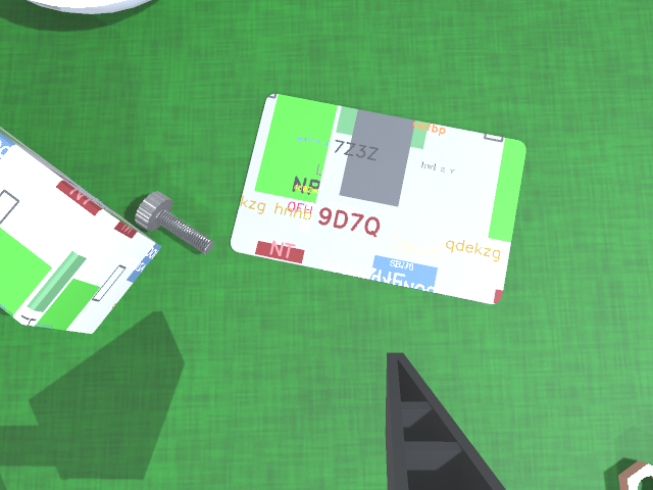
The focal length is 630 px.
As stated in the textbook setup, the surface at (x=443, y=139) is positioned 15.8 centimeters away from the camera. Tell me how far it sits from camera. The distance between the lens and the surface at (x=443, y=139) is 15.8 centimeters.
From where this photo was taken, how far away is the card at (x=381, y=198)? The range from the camera to the card at (x=381, y=198) is 15.6 centimeters.
